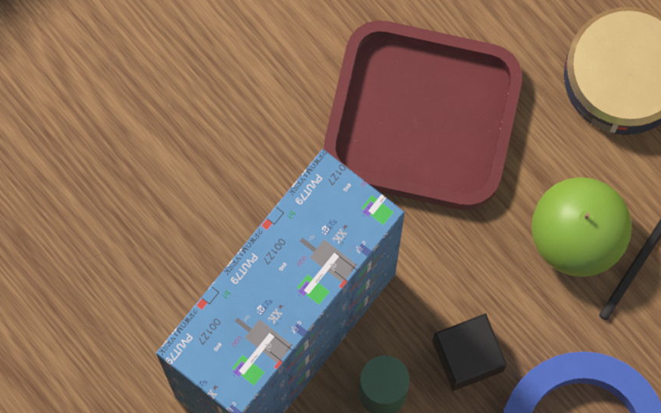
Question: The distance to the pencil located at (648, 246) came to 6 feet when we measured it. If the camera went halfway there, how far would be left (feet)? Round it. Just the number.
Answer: 3

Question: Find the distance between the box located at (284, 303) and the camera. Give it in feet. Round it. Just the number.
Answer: 5

